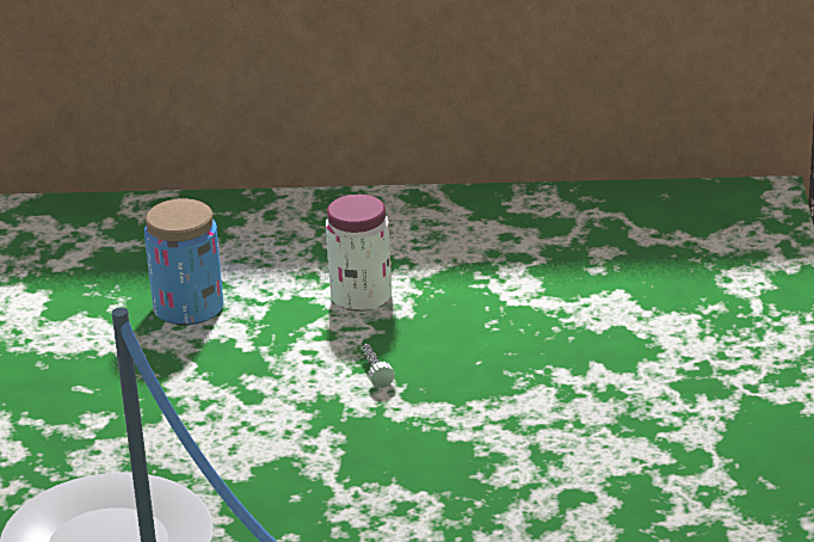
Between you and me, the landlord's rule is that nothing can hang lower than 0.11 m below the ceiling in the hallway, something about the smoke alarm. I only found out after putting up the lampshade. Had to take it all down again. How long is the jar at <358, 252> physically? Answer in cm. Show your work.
Distance ≈ 288.6 cm
Endpoints: (355, 194), (361, 310)
Size in pixels = sqrt((361 - 355)^2 + (310 - 194)^2) = 116 px
Focal length ≈ 2440 px
Physical size = distance * size in pixels / focal length = 288.6 * 116 / 2440 = 13.7 cm
